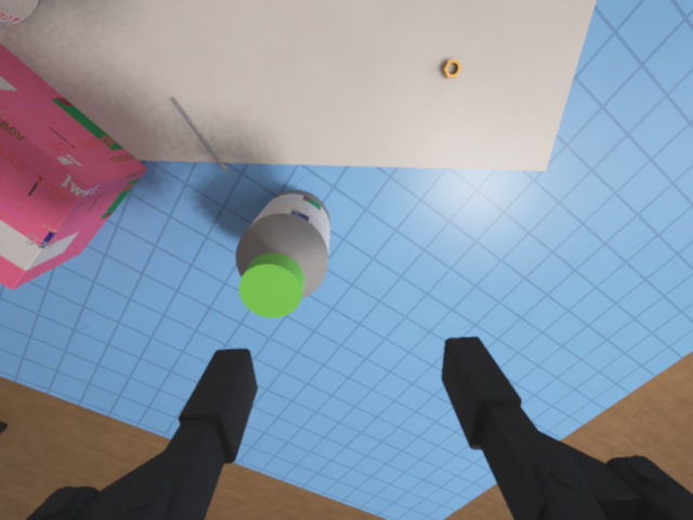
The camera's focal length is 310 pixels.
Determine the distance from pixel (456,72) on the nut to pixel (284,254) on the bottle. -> ~16.1 cm
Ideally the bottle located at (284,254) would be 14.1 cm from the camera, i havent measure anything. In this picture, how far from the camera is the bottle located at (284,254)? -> ~15.3 cm
